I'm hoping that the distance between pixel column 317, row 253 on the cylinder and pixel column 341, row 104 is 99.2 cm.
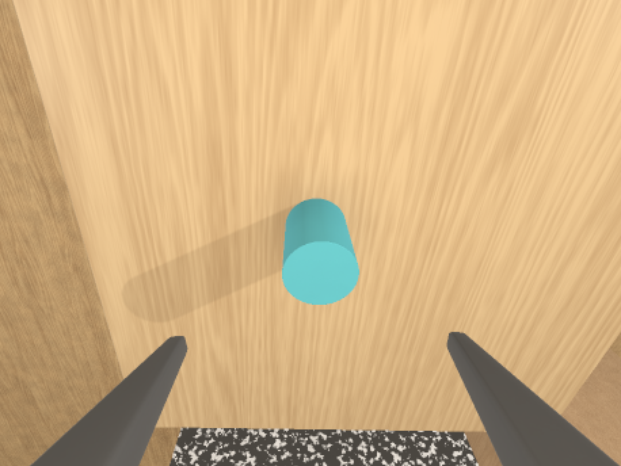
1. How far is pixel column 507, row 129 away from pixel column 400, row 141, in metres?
Roughly 0.08 metres
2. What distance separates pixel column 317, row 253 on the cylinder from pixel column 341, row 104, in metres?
Roughly 0.108 metres
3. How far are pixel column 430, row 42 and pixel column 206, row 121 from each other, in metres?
Roughly 0.16 metres
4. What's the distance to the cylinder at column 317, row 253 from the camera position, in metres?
Roughly 0.211 metres
